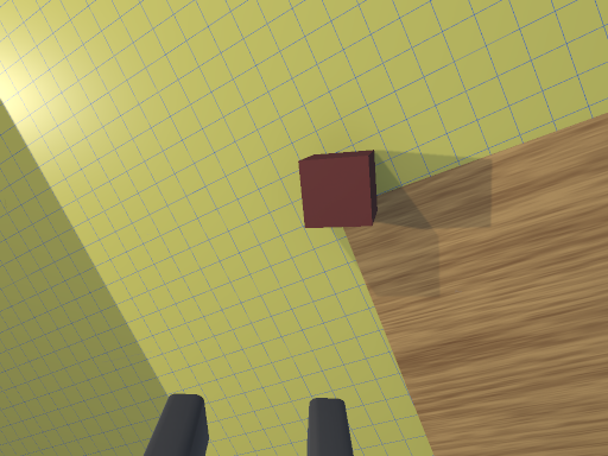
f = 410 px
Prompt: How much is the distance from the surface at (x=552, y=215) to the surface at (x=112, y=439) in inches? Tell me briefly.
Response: Roughly 13.6 in in a straight line.

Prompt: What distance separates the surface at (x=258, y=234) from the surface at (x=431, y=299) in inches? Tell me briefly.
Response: Looks like 4.2 in.

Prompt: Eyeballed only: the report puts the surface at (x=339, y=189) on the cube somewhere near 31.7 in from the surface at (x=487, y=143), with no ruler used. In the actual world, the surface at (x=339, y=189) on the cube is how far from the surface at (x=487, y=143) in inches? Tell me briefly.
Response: About 3.1 in, straight-line.

